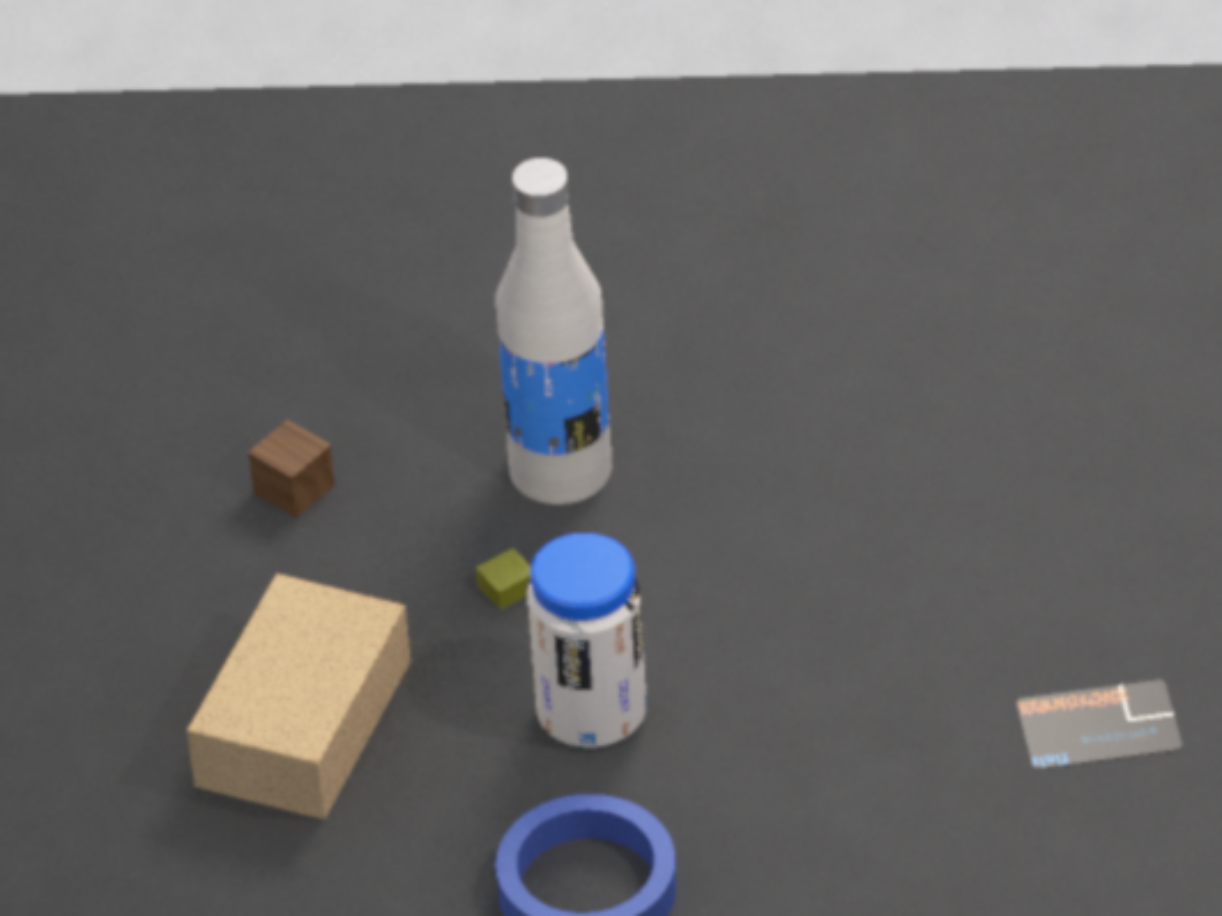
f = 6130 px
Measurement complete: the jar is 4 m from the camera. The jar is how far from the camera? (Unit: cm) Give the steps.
Depth ~ 400.0 cm, as given
Answer: 400.0 cm
